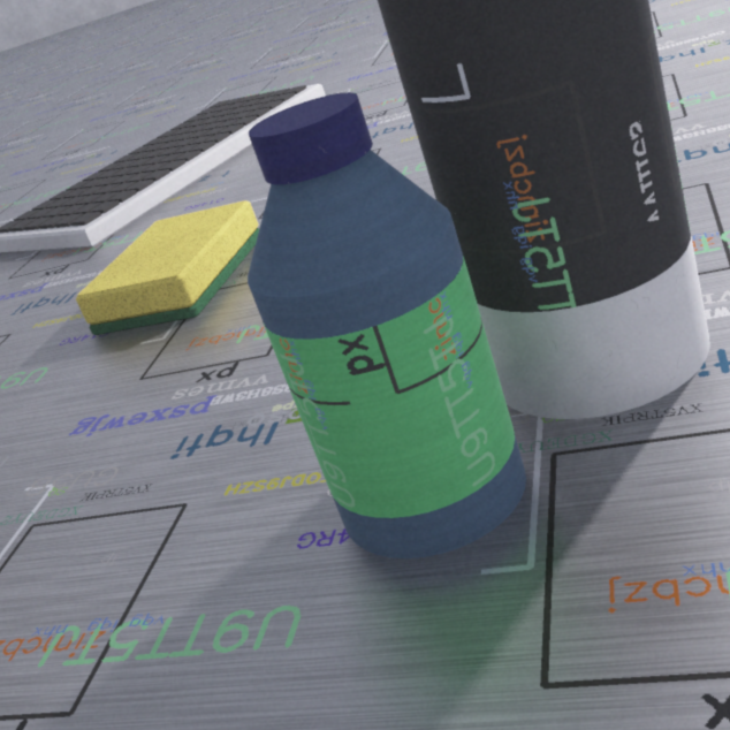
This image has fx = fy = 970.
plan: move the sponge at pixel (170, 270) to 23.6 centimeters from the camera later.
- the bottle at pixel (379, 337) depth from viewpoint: 24.7 centimeters
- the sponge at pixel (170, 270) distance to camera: 50 centimeters
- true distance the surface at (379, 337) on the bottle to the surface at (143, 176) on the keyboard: 54.9 centimeters
